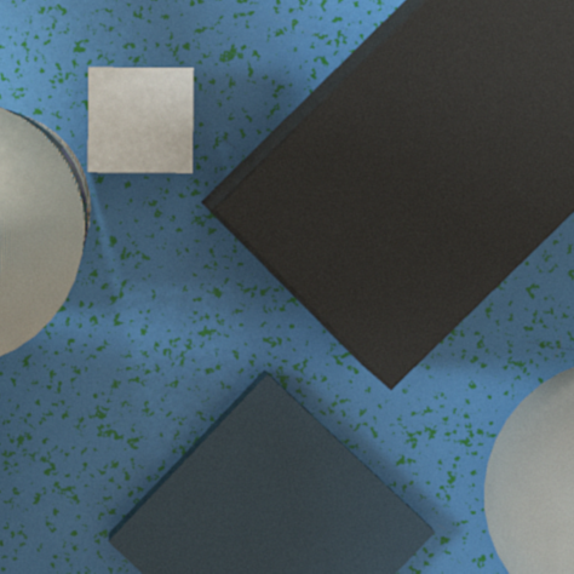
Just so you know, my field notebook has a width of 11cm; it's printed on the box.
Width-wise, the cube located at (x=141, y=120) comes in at 3cm.
